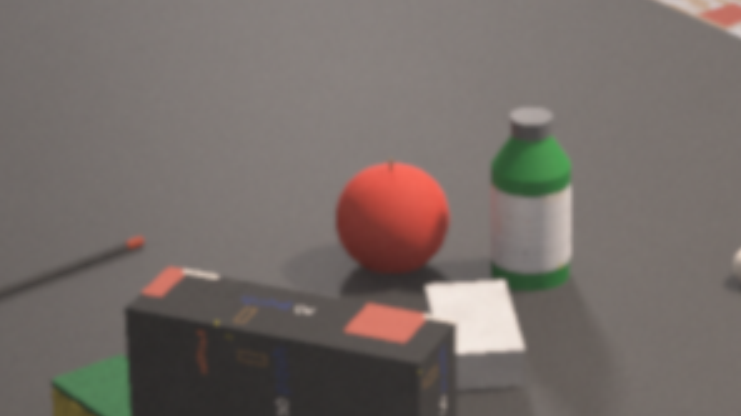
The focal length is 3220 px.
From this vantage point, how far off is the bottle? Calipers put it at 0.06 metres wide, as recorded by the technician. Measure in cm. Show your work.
Physical size = 6.0 cm (from the question)
Edge pixels: (491, 199), (569, 199)
Size in pixels = 569 - 491 = 78 px
Depth = focal length * physical size / size in pixels = 3220 * 6.0 / 78 = 247.7 cm
